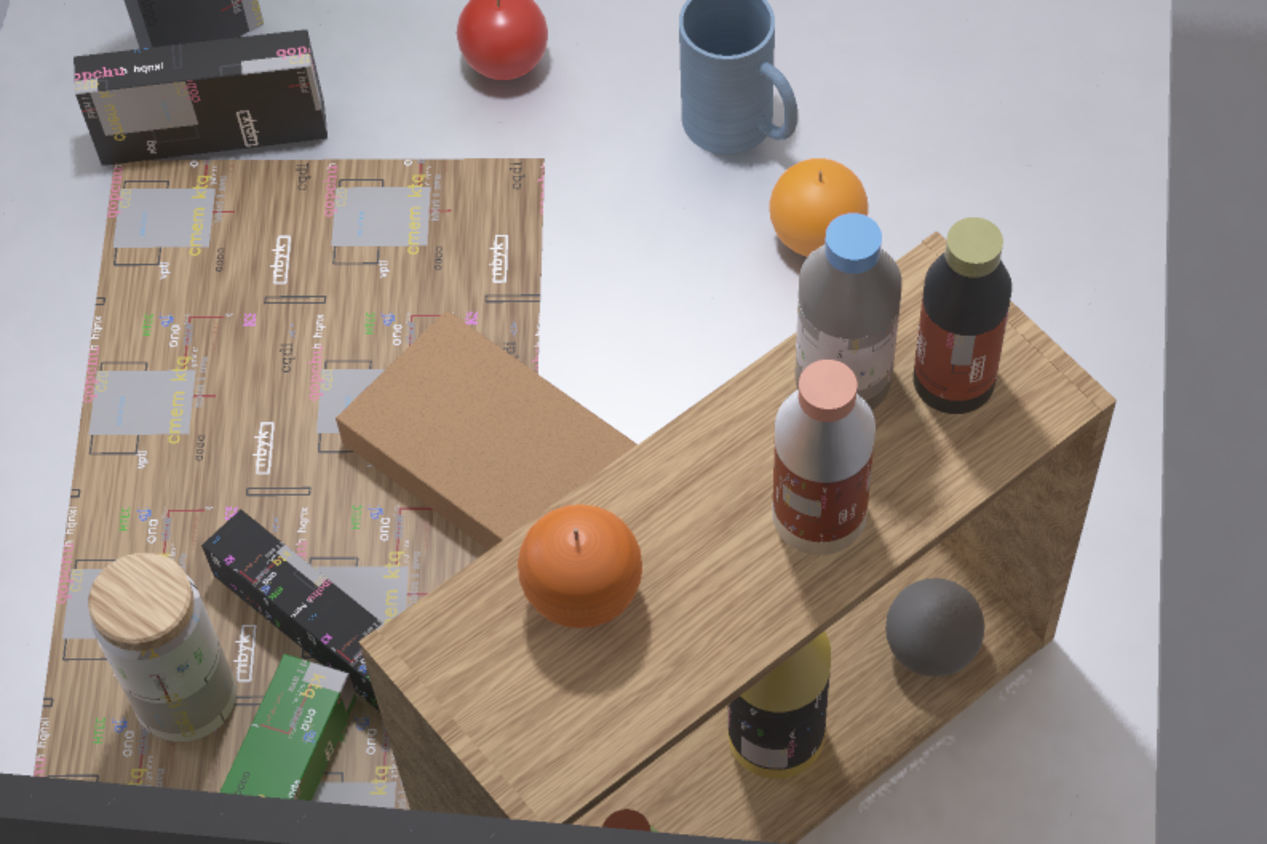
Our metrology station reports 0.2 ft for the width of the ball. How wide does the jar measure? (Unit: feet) 0.2 ft wide.
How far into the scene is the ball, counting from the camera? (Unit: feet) The camera is 5 ft from the ball.
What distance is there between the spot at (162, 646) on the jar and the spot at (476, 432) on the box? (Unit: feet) Straight line: 0.9 ft.
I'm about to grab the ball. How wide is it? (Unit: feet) It's 0.2 ft.
